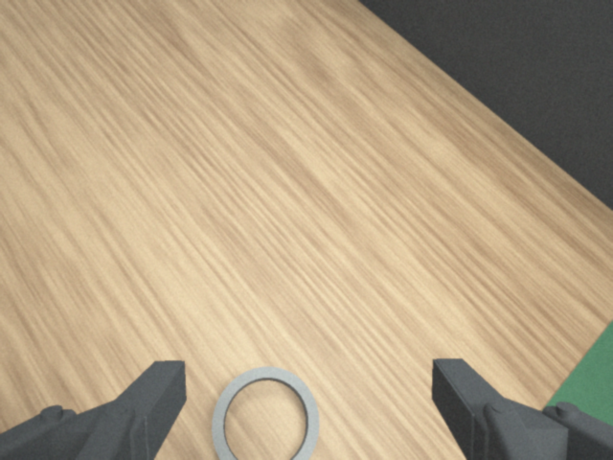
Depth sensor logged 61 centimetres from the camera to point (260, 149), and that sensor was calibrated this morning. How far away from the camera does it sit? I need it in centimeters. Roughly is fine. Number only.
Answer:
61
